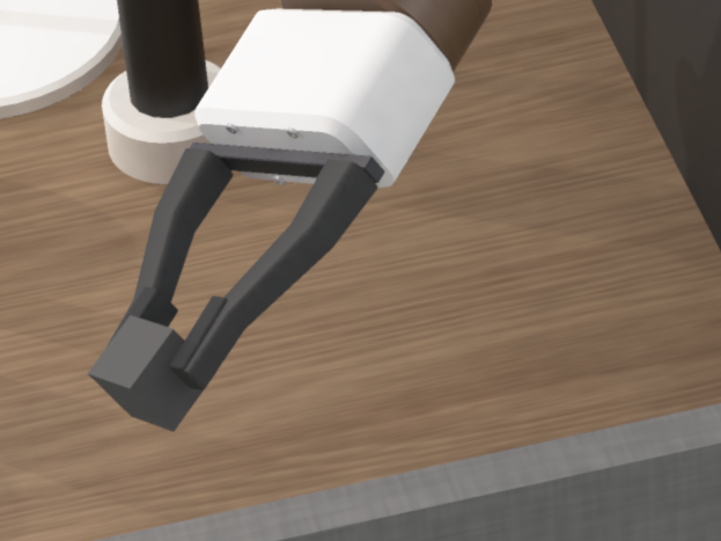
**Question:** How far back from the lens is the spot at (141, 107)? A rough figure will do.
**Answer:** Somewhere near 164 cm.

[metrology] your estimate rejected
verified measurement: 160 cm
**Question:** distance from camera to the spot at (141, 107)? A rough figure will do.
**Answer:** That's 160 cm.

